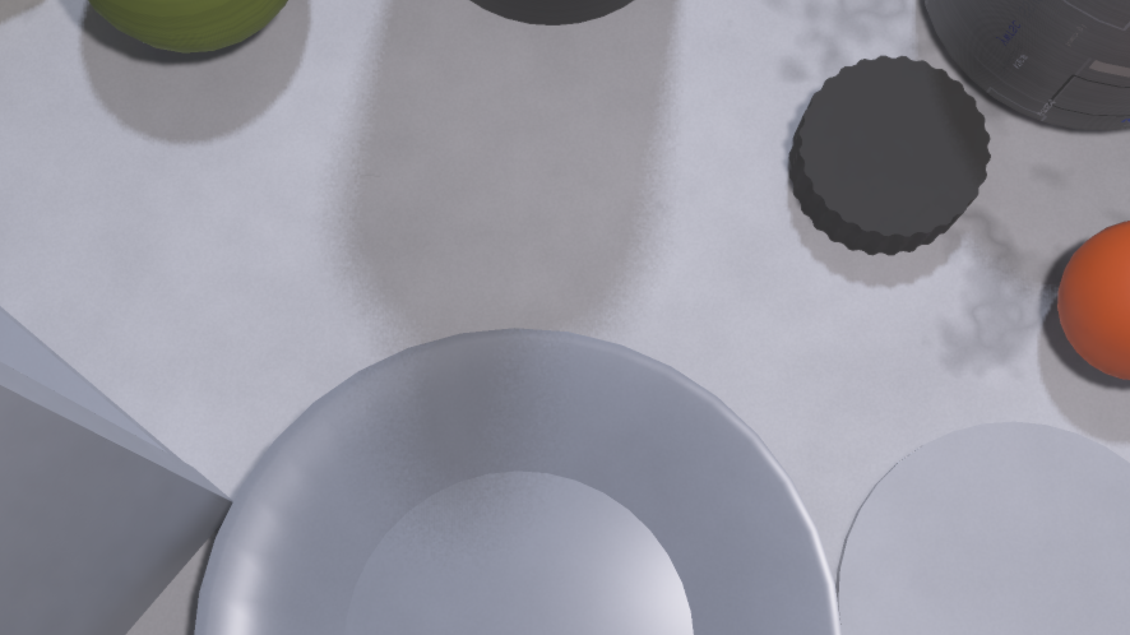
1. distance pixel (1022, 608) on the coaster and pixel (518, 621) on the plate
12.4 centimetres.
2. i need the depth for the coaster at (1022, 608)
35.6 centimetres.
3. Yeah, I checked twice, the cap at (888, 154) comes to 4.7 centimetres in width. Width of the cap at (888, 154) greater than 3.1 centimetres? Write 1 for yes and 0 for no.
1
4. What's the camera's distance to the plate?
35.2 centimetres.
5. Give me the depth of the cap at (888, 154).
36.2 centimetres.
